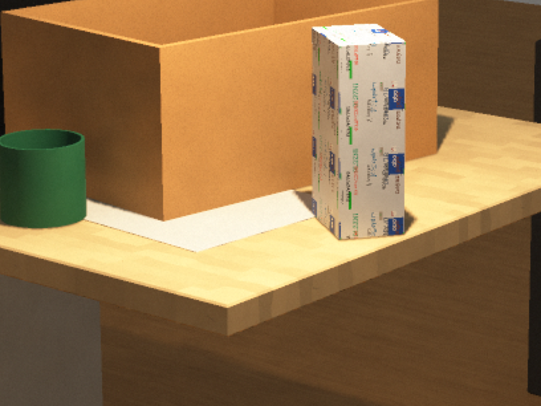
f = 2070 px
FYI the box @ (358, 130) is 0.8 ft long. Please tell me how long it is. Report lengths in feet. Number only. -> 0.8
